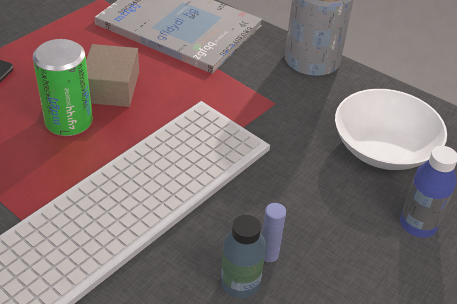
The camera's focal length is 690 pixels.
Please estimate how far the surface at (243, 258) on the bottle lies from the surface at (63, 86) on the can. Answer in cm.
34

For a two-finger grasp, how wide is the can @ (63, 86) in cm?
6

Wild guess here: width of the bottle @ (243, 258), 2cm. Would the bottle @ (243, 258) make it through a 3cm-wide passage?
No.

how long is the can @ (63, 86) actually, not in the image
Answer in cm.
13

